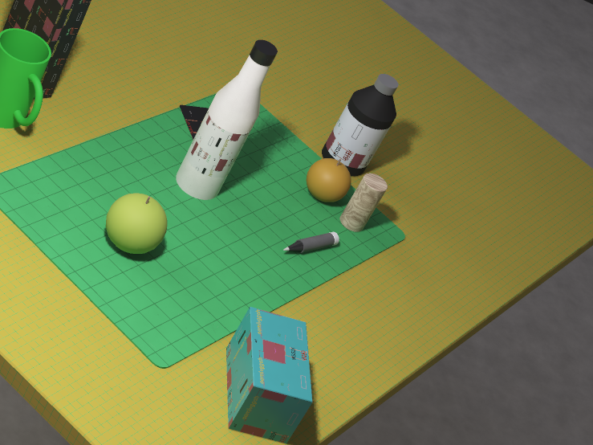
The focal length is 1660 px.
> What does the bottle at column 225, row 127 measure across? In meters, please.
around 0.06 metres
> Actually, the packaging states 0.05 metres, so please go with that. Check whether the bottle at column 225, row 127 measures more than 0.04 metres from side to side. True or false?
true
